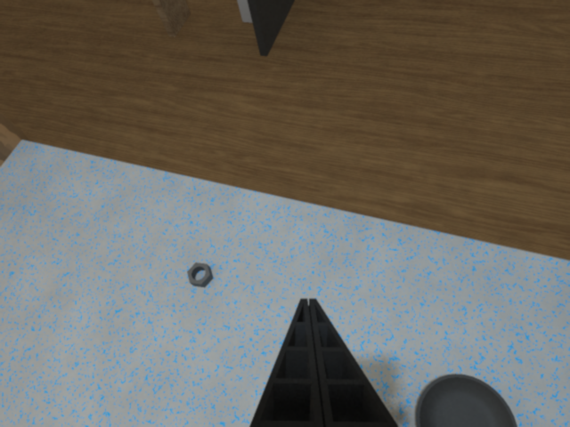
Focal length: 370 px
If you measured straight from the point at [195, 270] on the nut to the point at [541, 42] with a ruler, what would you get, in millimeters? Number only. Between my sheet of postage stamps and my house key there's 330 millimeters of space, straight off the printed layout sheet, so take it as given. 1717
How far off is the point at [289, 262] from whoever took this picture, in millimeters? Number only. 448
